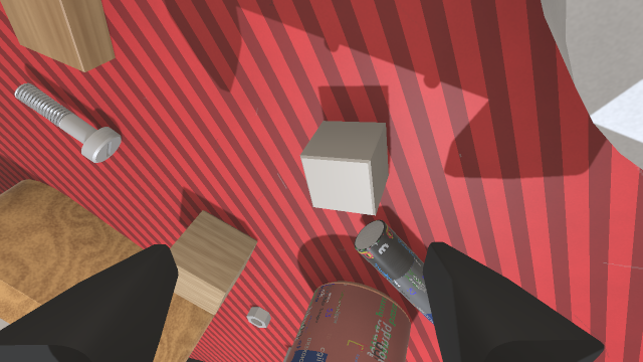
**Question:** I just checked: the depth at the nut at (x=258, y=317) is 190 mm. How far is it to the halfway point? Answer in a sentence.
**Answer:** That comes to 95 mm.

